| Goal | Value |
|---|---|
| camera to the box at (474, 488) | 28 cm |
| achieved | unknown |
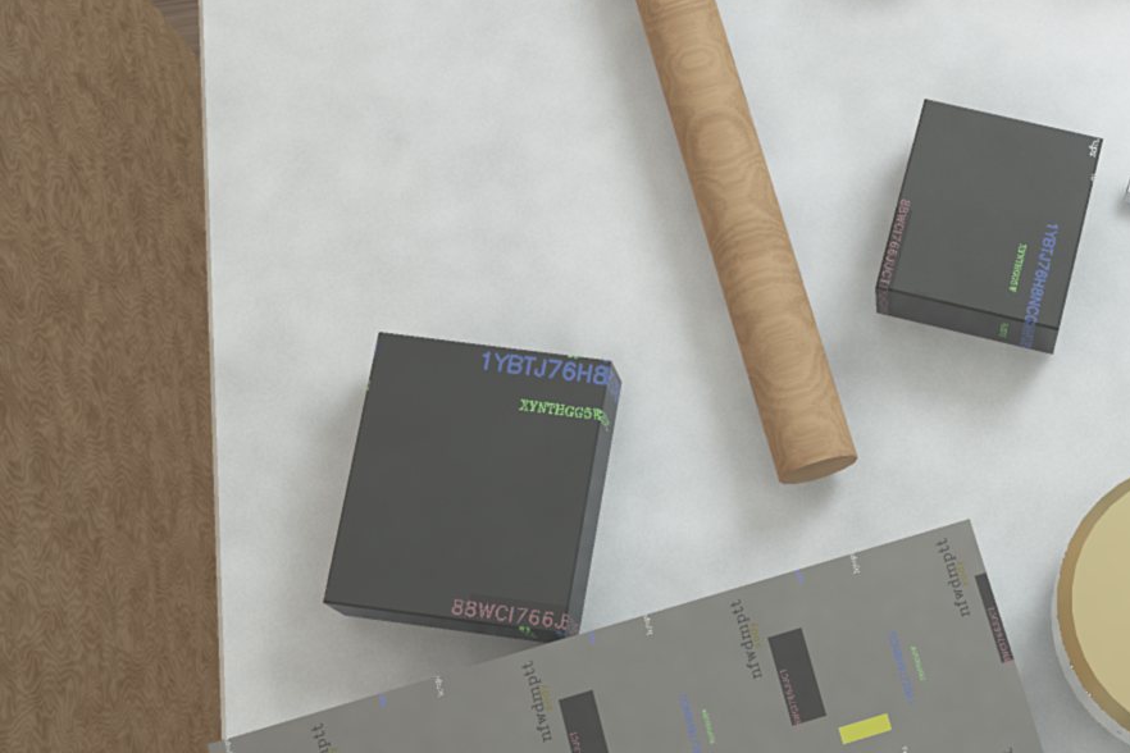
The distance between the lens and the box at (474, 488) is 65 cm.
